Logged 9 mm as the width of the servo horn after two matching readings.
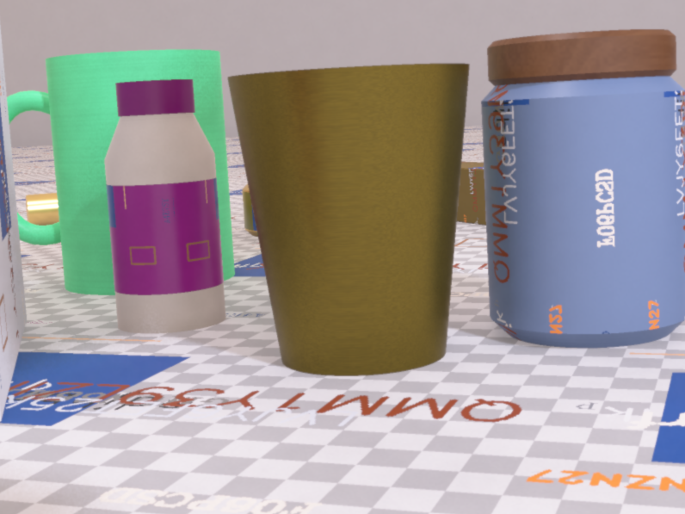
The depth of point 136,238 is 409 mm.
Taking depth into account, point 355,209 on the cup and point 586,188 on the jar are 76 mm apart.
